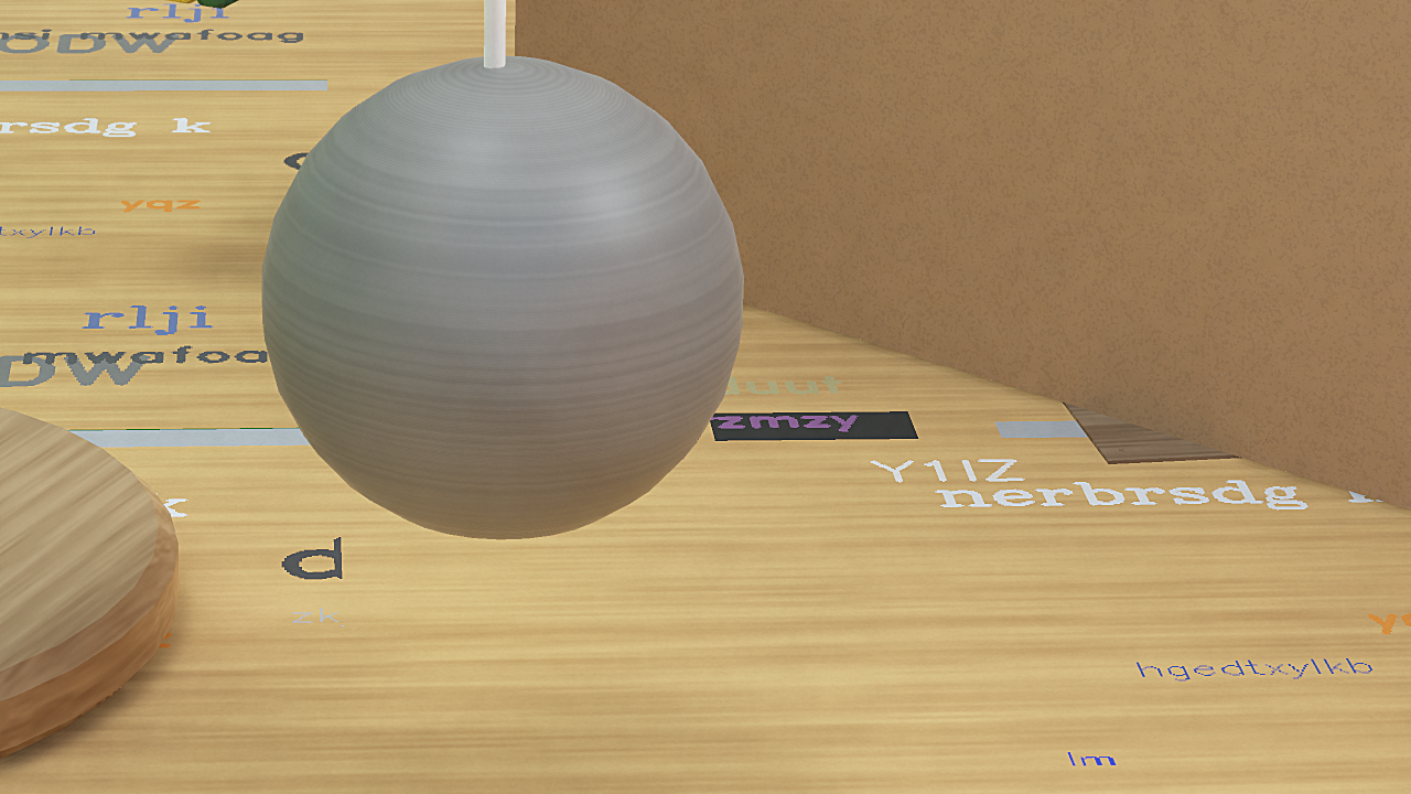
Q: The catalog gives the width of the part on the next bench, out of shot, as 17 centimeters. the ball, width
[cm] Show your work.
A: Depth ≈ 51.6 cm
Edges: (262, 297), (742, 297)
Span in the image = 742 − 262 = 480 px
Focal length ≈ 3810 px
Physical span = depth × span in the image ÷ focal length = 51.6 × 480 ÷ 3810 = 6.5 cm
